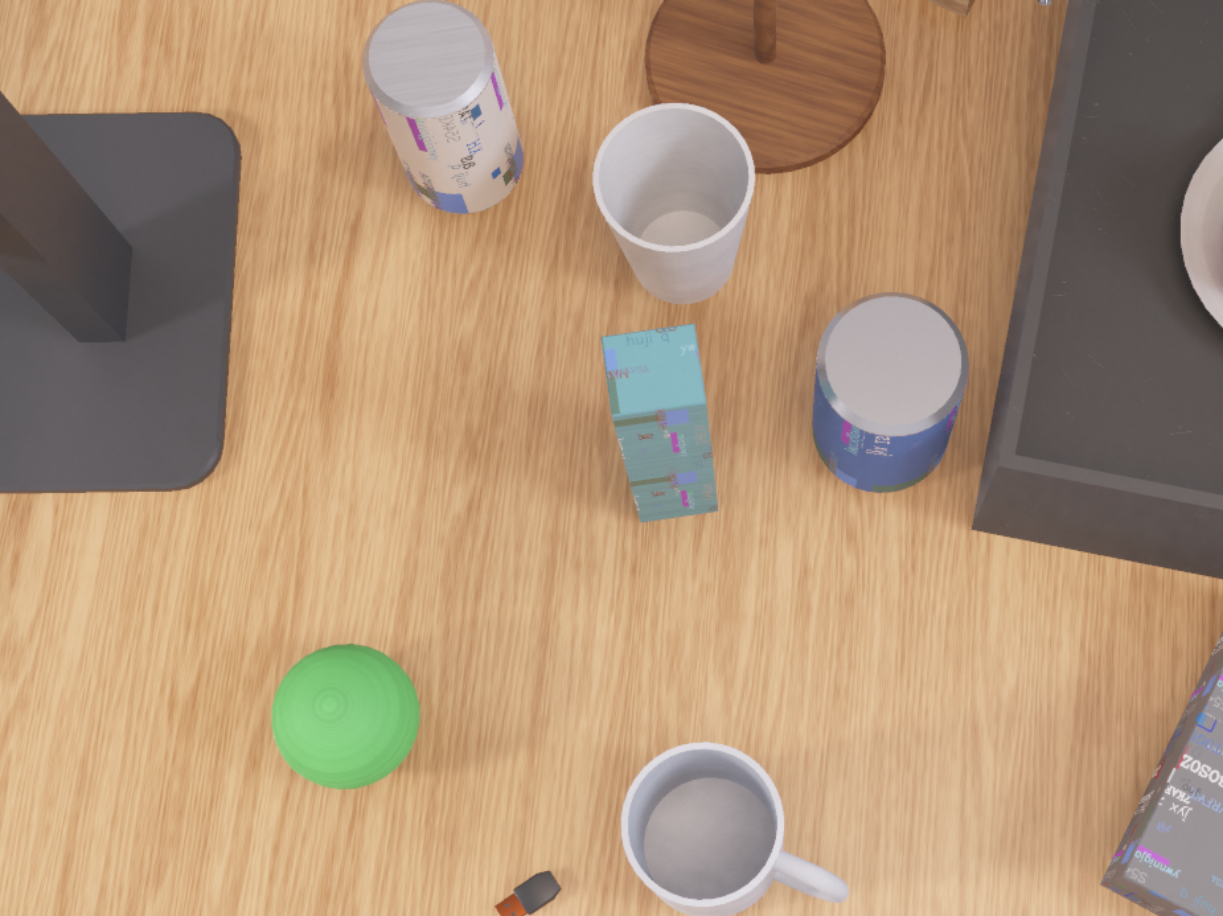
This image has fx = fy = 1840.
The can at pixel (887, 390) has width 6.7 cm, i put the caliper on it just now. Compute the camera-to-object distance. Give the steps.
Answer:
Actual span ≈ 6.7 cm (as stated)
Endpoints: (816, 372), (956, 412)
Span in pixels = sqrt((956 - 816)^2 + (412 - 372)^2) = 146 px
Depth = focal length * actual span / span in pixels = 1840 * 6.7 / 146 = 84.4 cm
